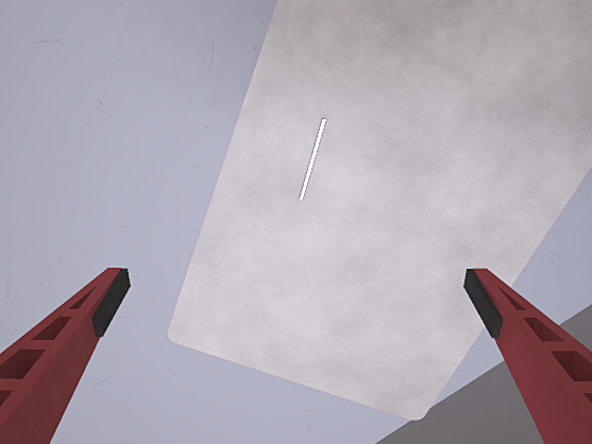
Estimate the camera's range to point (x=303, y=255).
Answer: The depth is 435 mm.
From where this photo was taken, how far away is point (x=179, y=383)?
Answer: 502 mm, roughly.
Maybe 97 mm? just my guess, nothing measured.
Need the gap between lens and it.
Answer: Depth: 502 mm.
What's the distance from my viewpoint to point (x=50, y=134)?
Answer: Depth: 399 mm.
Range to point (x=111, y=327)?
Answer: Around 476 mm.
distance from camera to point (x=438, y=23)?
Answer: Approximately 354 mm.
